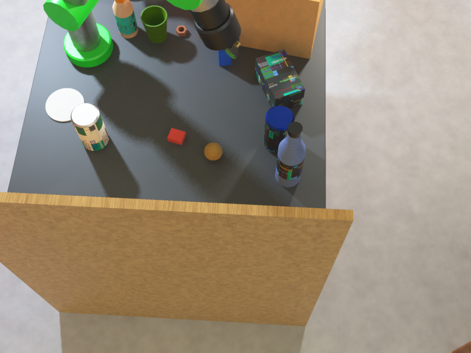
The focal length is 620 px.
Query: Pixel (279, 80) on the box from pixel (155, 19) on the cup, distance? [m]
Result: 0.38
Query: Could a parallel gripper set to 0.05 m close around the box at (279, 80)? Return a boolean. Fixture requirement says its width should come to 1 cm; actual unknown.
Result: false
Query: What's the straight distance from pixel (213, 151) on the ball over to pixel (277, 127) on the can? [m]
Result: 0.17
